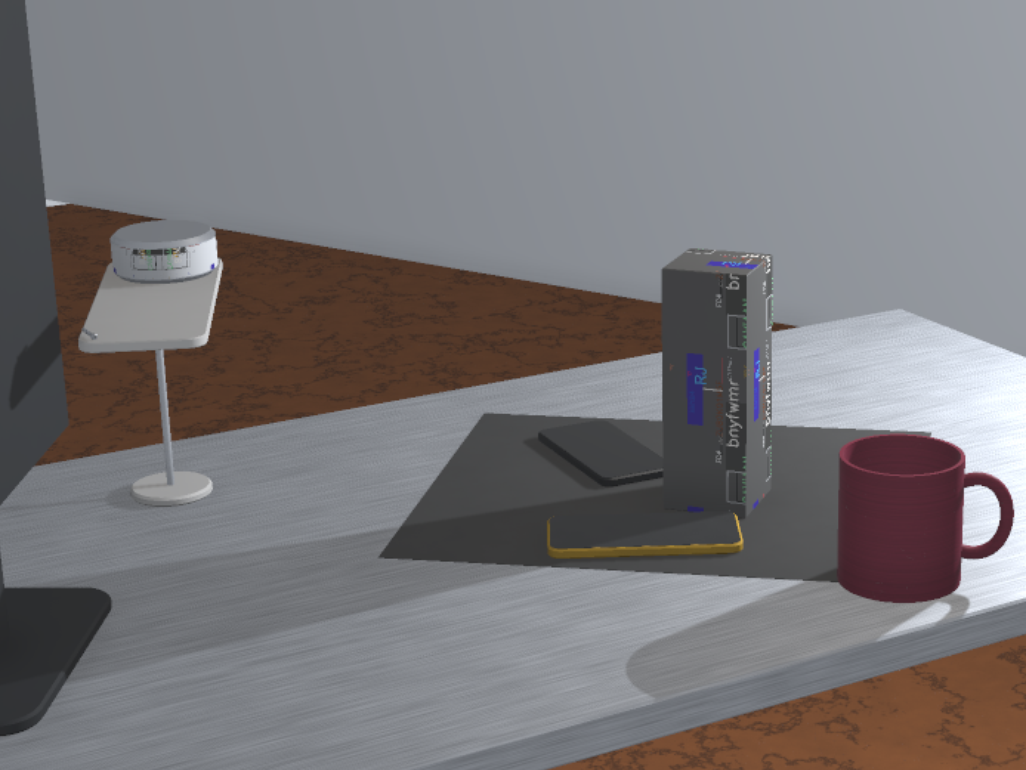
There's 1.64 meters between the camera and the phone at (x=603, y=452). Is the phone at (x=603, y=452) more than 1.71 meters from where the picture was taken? no
